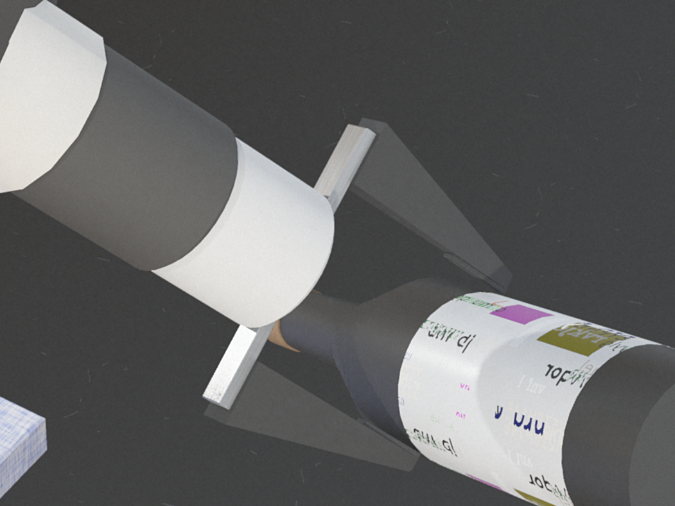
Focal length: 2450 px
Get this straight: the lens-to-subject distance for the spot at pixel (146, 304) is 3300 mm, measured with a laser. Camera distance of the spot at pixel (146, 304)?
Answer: It's 3300 mm away.
